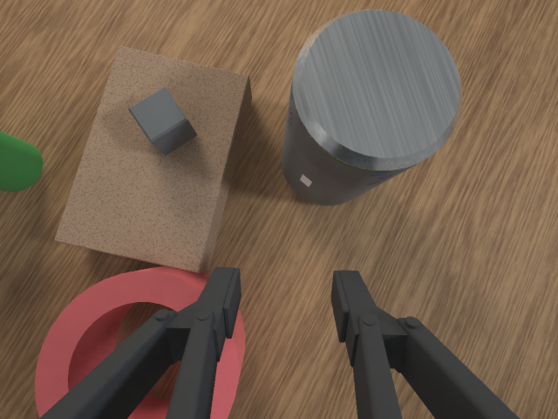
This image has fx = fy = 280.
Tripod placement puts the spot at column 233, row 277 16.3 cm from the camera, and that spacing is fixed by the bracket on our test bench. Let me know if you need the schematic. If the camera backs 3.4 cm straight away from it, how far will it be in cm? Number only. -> 19.7
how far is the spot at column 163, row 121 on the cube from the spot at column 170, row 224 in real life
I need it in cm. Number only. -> 8.4
